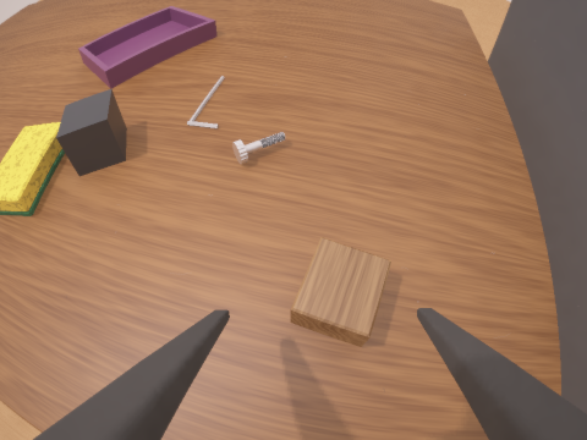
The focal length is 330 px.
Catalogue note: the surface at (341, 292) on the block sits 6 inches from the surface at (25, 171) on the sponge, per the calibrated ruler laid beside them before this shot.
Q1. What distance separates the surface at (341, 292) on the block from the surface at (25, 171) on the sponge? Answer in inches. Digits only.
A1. 6

